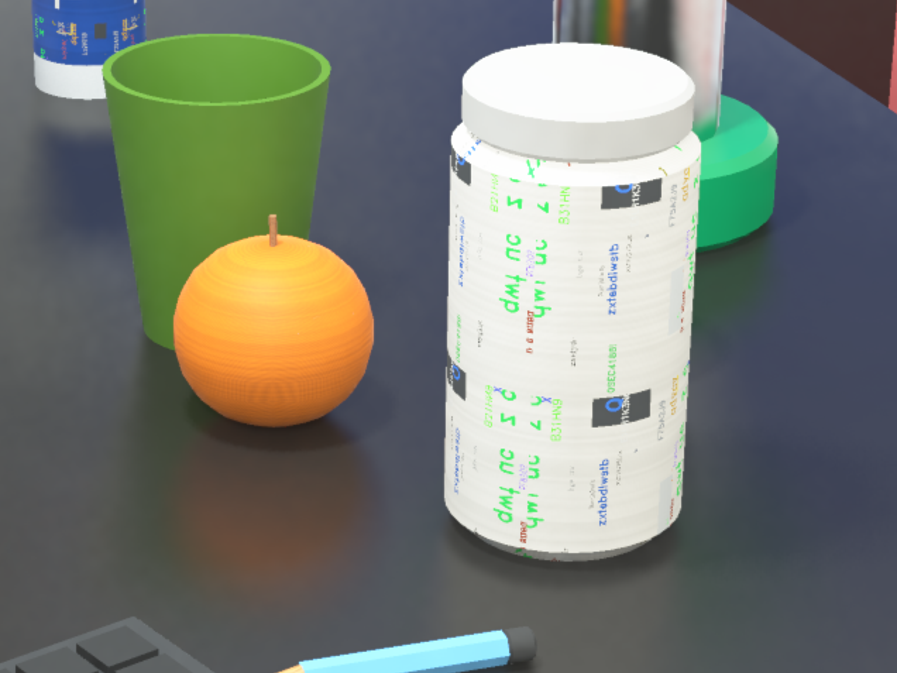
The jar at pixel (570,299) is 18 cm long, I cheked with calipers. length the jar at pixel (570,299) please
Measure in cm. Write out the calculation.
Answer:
Physical size ≈ 18.0 cm, as given
No estimate is needed, so the answer is 18.0 cm.
